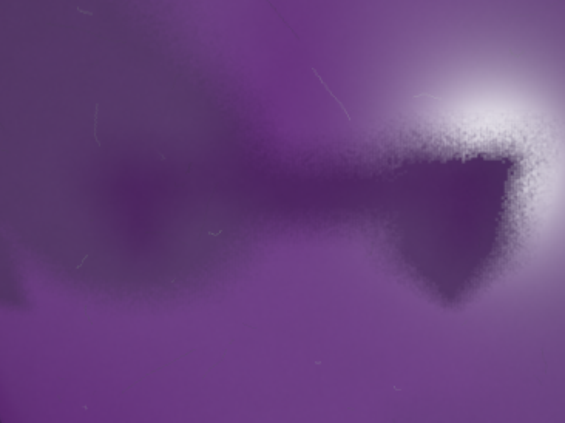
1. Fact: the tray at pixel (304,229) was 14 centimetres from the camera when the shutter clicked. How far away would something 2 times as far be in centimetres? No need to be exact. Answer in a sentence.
Going by the figure you gave, it's 28 centimetres.
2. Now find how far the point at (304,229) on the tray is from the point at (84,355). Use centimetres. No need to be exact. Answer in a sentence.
I get 7 centimetres.
